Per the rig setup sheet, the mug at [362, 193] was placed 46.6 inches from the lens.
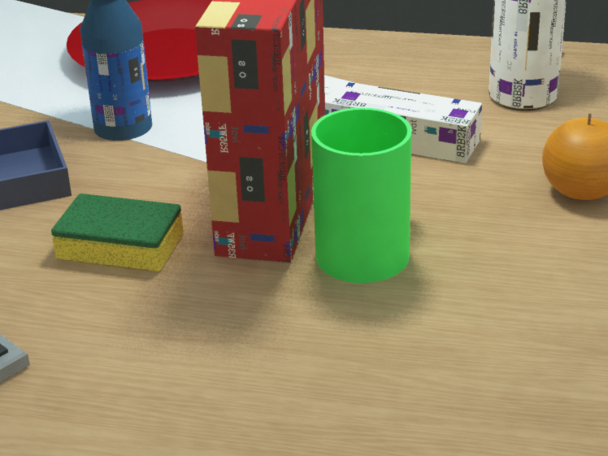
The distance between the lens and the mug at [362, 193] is 46.6 inches.
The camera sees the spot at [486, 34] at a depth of 84.4 inches.
